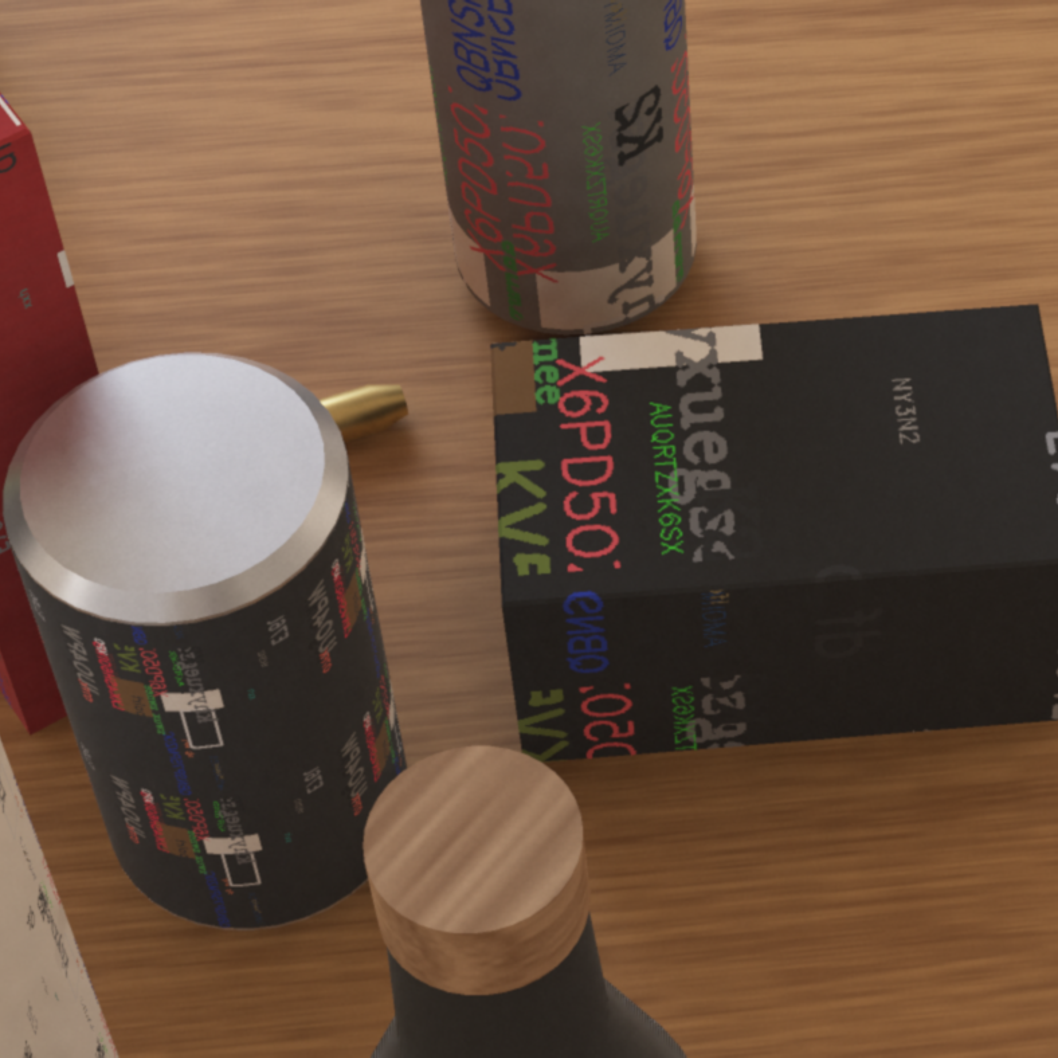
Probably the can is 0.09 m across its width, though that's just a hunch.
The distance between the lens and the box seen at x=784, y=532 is 0.68 m.
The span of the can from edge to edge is 0.06 m.
